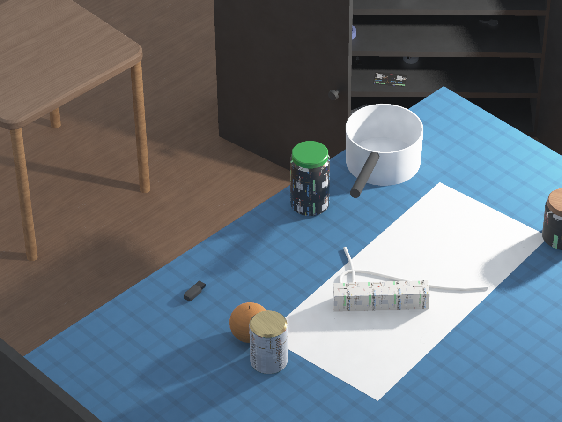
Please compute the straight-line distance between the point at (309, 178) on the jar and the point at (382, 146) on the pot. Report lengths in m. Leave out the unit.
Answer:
0.31
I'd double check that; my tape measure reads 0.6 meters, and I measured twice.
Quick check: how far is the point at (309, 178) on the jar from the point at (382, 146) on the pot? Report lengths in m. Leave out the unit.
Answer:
0.6
